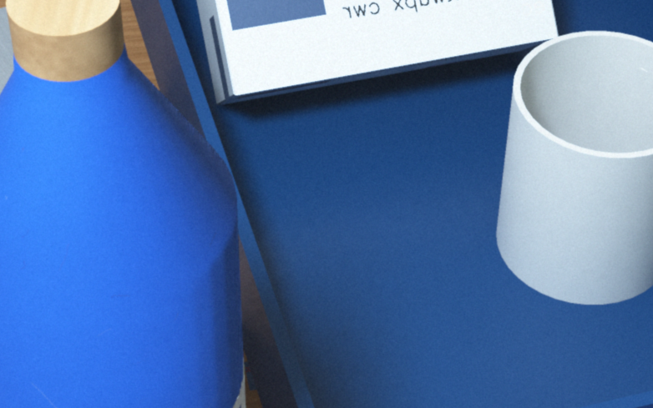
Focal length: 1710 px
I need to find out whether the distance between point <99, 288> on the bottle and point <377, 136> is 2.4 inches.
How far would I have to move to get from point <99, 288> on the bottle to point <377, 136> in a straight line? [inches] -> 15.9 inches.
